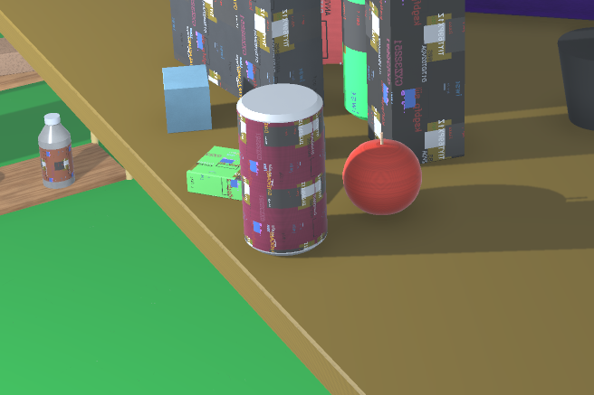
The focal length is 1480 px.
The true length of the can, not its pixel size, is 5 inches.
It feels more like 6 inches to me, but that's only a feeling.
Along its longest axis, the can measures 5 inches.
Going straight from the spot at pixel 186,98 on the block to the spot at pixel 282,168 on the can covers 10 inches.
